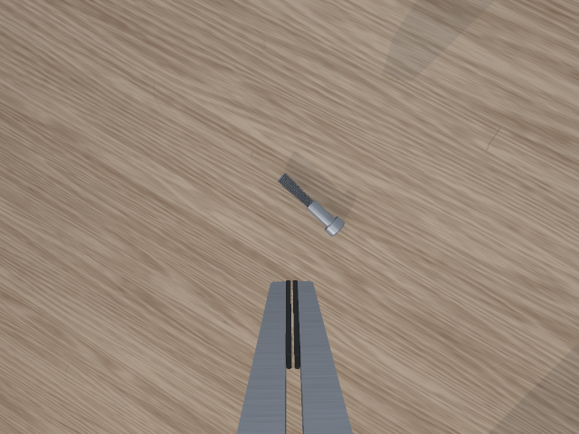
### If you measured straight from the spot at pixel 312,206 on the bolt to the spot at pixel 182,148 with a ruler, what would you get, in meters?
0.1 meters

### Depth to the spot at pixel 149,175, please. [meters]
0.196 meters

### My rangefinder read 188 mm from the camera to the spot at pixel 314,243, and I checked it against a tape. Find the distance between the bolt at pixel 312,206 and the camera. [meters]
0.174 meters

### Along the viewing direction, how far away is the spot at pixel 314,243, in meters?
0.188 meters

